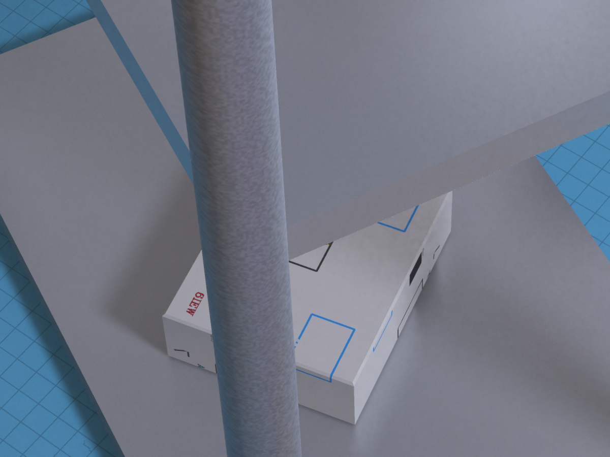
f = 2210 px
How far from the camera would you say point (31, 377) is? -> 738 millimeters
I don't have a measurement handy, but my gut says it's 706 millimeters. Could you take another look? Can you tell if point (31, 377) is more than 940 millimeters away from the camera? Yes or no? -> no
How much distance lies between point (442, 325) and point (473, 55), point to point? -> 302 millimeters
